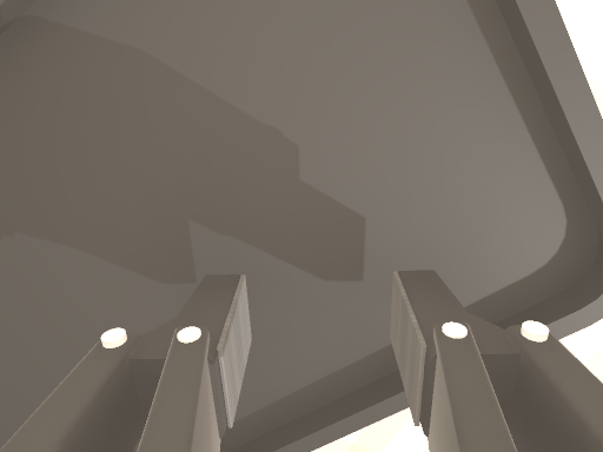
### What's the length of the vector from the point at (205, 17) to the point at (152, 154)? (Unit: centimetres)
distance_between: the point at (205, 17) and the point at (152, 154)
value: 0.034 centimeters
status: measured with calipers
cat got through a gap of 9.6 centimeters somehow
That 0.034 centimeters doesn't fit this picture. I'd estimate 3.8 centimeters.

